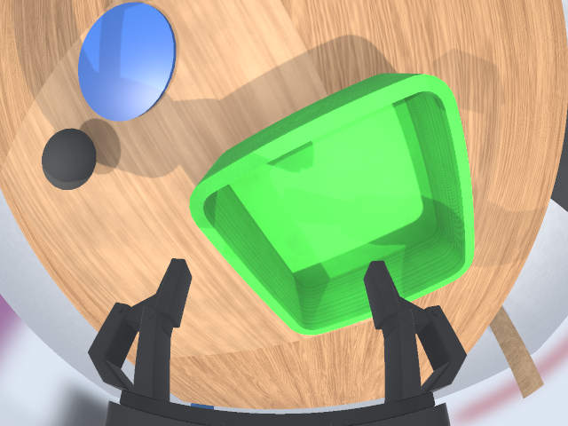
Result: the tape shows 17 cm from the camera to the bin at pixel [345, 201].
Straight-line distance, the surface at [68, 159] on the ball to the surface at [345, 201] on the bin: 20 cm.
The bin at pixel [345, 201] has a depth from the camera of 17 cm.
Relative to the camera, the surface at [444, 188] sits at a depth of 13 cm.
